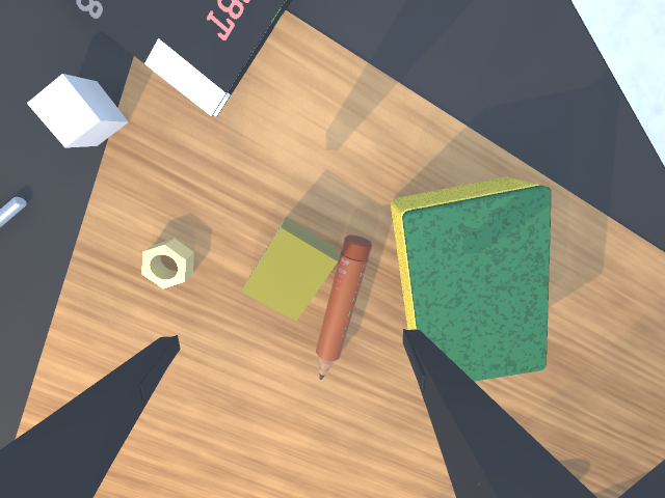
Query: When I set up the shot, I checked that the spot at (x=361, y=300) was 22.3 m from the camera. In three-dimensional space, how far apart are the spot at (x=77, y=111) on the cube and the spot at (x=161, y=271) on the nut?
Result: 9.6 cm
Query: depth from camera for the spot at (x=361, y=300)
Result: That 22.3 m doesn't fit this picture. I'd estimate 22.3 cm.
